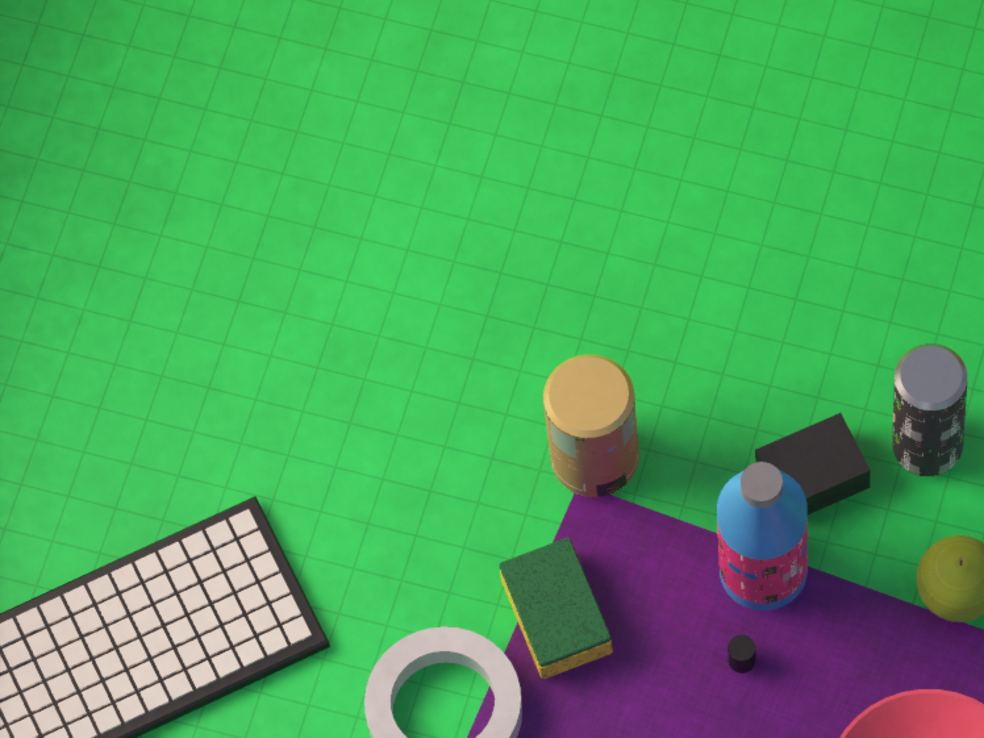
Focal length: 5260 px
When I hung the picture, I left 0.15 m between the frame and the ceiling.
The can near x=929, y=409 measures 0.05 m across.
